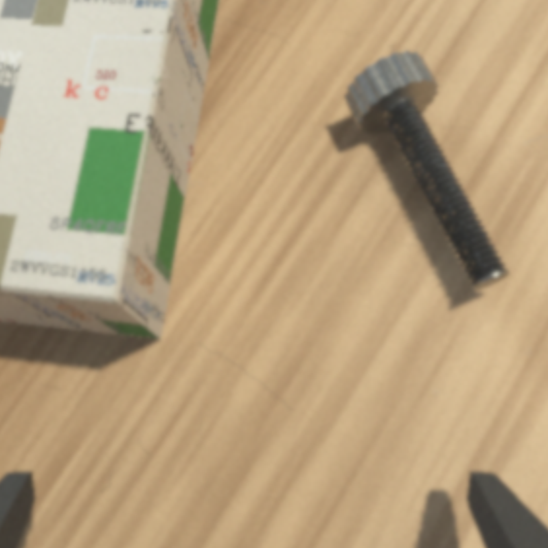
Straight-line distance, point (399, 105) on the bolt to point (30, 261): 84 mm.
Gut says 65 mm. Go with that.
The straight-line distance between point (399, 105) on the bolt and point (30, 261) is 84 mm.
